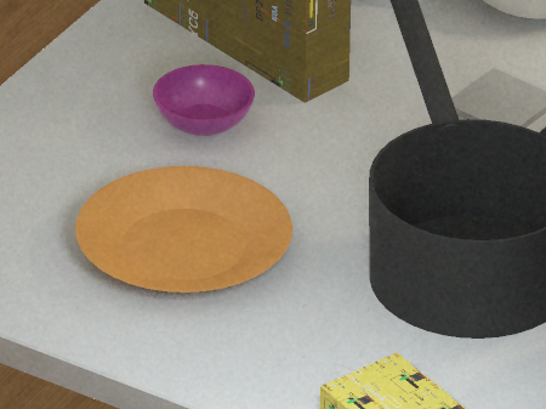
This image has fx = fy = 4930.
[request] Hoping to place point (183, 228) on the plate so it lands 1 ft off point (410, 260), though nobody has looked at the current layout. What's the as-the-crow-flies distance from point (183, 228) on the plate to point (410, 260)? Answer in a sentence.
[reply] Between point (183, 228) on the plate and point (410, 260), the distance is 0.7 ft.
